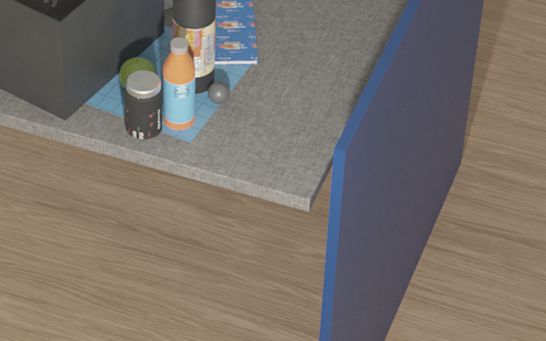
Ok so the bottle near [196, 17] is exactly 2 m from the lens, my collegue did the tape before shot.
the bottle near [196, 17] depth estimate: 2 m
